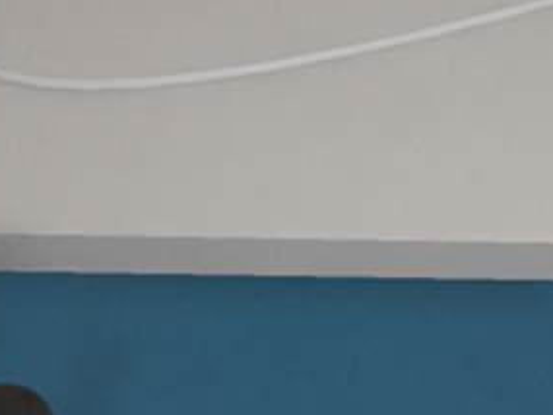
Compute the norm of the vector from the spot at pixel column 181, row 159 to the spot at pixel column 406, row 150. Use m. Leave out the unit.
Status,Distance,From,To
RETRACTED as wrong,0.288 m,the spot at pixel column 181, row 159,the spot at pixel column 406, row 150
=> 0.083
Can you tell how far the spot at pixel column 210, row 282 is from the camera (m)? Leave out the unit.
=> 1.022
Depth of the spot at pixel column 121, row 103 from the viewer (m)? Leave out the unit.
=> 0.259
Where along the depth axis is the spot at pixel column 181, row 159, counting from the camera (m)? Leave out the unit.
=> 0.244
